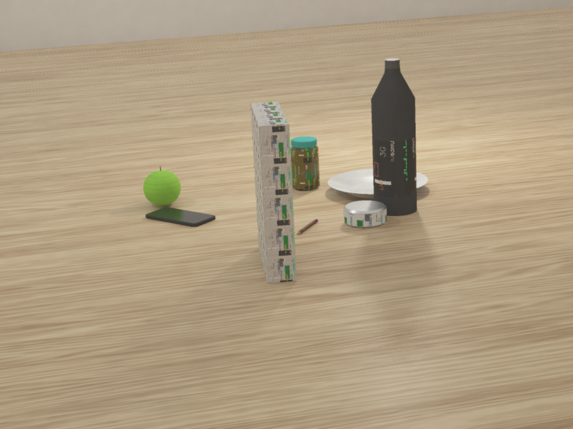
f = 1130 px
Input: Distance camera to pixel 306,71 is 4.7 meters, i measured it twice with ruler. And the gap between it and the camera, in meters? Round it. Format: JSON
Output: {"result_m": 4.7}
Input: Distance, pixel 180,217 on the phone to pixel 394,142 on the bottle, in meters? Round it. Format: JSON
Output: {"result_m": 0.5}
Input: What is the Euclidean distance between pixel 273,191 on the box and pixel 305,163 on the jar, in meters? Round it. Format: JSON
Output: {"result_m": 0.7}
